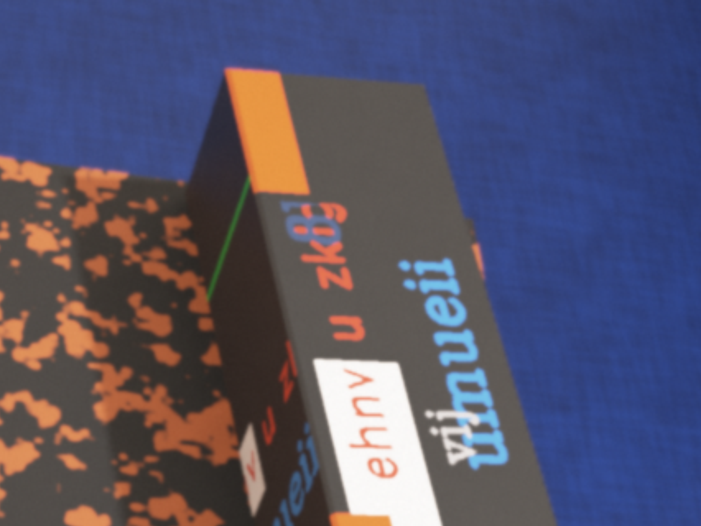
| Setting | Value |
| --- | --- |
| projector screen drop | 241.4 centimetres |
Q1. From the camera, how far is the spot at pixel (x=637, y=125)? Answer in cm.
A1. 183 centimetres.

